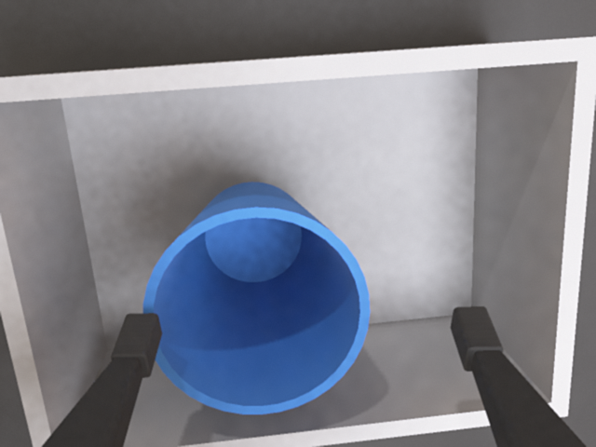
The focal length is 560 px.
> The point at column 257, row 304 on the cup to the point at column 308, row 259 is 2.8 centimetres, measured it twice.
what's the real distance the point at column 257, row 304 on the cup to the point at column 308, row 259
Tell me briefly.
Using the given value, 2.8 centimetres.
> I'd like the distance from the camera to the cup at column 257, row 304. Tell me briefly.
The depth is 22.9 centimetres.
